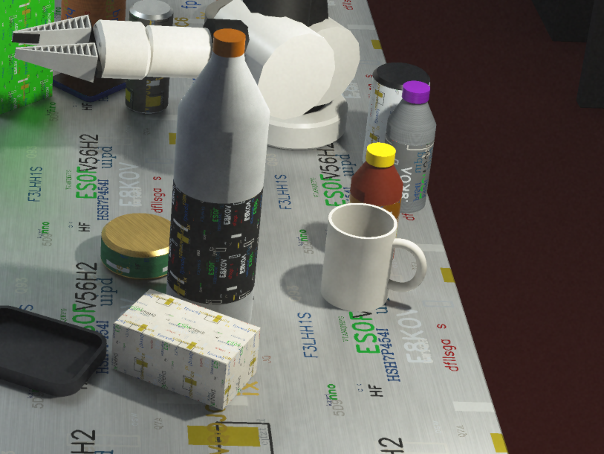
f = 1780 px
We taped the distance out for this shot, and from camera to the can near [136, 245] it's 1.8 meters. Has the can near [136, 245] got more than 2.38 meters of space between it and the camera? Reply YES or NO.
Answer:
NO
